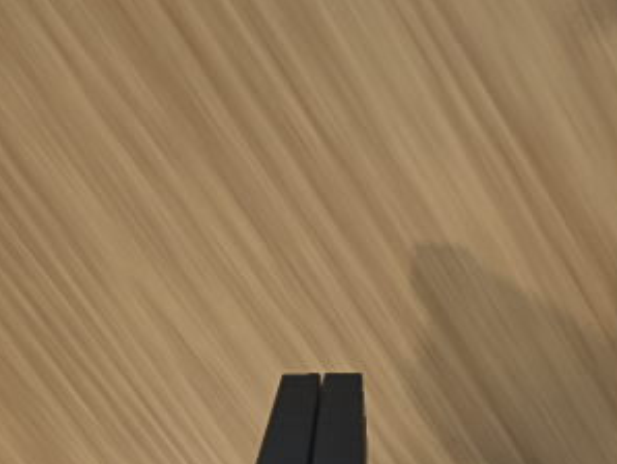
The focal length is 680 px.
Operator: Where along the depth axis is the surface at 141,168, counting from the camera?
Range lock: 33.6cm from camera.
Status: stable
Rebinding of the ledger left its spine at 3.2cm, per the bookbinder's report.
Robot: 33.6cm.
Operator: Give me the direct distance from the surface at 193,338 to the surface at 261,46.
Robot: 15.1cm.
